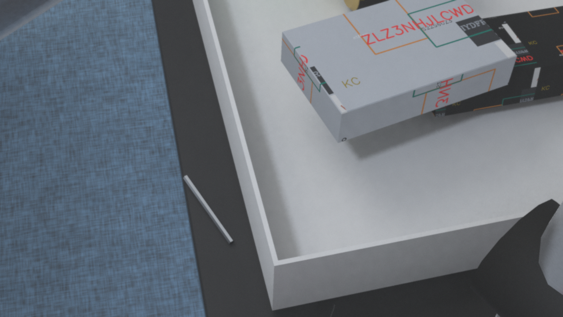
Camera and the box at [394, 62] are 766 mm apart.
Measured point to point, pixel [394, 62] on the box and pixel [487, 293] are 290 mm apart.
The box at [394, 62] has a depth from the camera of 766 mm.
